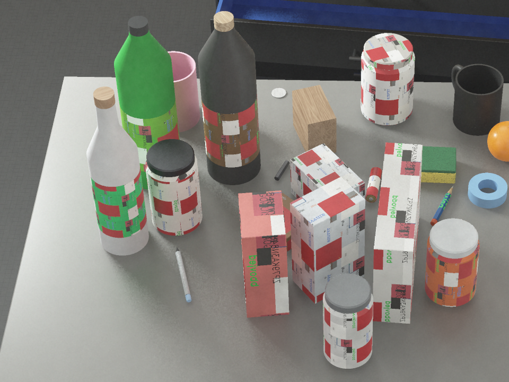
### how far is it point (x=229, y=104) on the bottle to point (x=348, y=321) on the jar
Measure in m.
Measured point to point, point (x=229, y=104) on the bottle and point (x=348, y=321) on the jar are 0.4 metres apart.

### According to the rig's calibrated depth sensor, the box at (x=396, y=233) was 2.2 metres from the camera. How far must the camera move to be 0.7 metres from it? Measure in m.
Going by the figure you gave, it's 1.5 metres.

